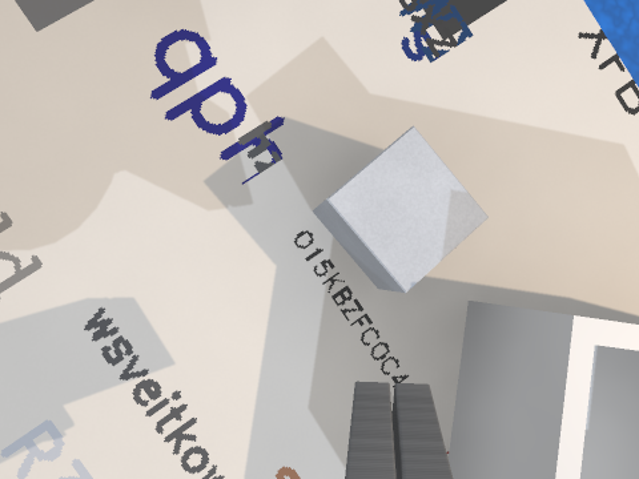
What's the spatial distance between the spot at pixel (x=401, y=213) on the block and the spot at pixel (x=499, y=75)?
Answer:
7.2 centimeters
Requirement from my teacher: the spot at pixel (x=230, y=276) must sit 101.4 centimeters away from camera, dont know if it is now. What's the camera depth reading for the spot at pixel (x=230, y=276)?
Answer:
17.3 centimeters
